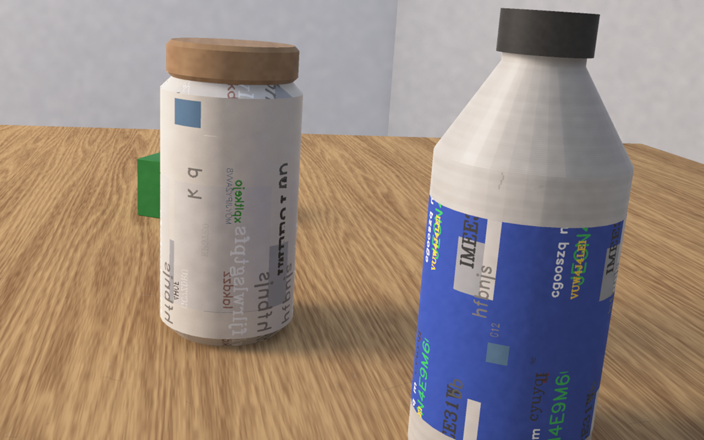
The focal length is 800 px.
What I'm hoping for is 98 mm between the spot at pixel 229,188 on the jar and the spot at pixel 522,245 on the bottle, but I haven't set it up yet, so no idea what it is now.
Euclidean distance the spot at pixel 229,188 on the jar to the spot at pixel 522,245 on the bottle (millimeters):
137
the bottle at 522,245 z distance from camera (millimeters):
232
